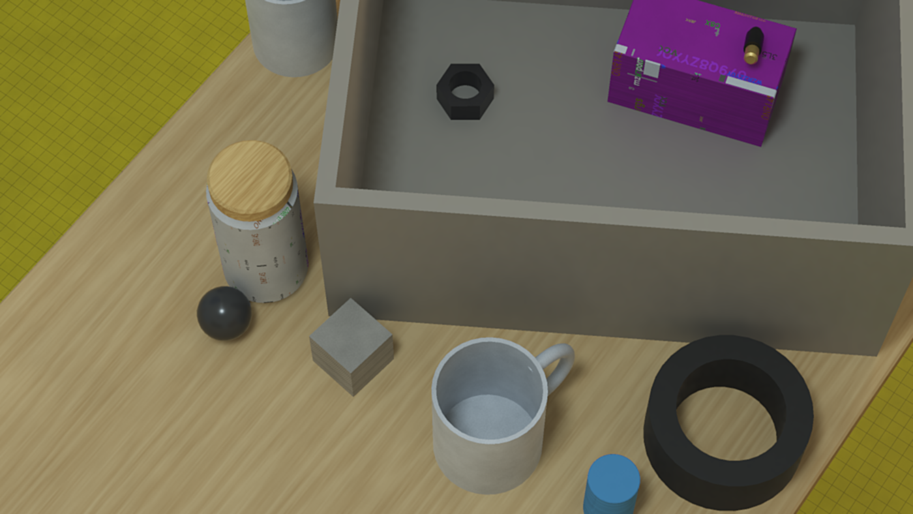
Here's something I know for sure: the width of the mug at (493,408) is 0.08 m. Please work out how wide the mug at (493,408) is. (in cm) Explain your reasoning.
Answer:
Physical span ~ 8.0 cm (given)
So the width is 8.0 cm.
